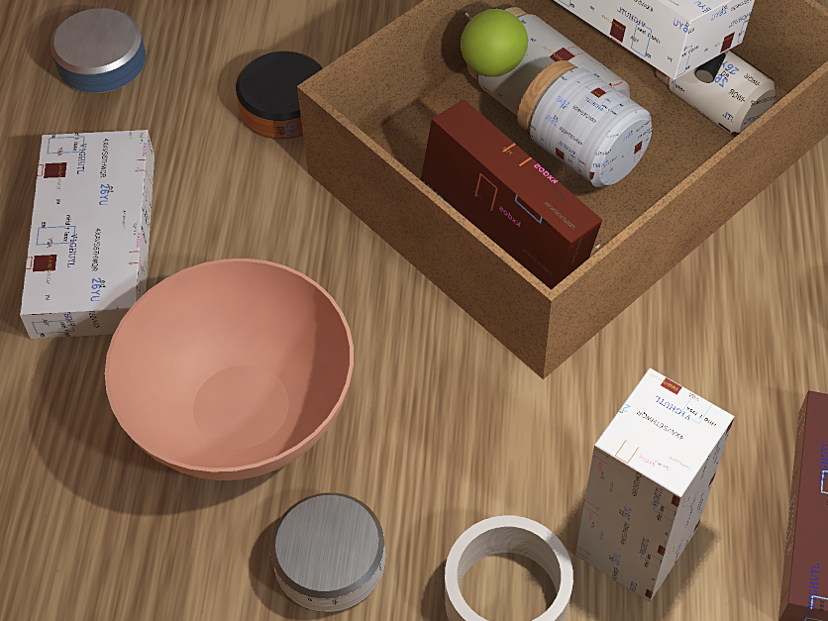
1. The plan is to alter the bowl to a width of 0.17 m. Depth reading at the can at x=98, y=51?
1.374 m.
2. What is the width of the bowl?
0.19 m.
